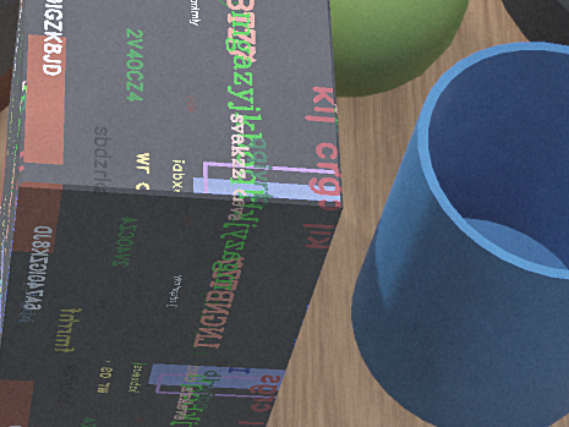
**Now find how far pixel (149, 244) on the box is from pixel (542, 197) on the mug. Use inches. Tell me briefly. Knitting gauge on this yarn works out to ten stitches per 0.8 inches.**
From pixel (542, 197) on the mug to pixel (149, 244) on the box it is 9.9 inches.

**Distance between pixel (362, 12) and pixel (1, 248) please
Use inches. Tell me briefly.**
In the real scene, pixel (362, 12) and pixel (1, 248) are separated by 7.3 inches, point to point.

